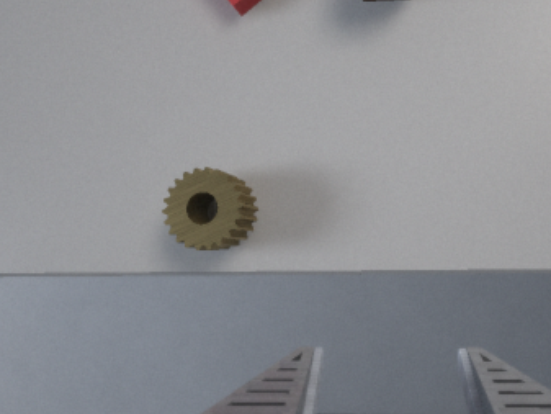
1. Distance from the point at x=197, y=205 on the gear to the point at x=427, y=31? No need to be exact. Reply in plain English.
The distance from the point at x=197, y=205 on the gear to the point at x=427, y=31 is 14 cm.
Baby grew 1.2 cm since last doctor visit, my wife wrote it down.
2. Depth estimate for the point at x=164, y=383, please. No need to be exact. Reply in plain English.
The camera is separated from the point at x=164, y=383 by 97 cm.
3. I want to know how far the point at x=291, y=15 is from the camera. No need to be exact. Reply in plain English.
The distance from the camera to the point at x=291, y=15 is 24 cm.
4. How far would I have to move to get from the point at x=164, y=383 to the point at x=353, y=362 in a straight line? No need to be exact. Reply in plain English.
A string stretched from the point at x=164, y=383 to the point at x=353, y=362 would measure 37 cm.
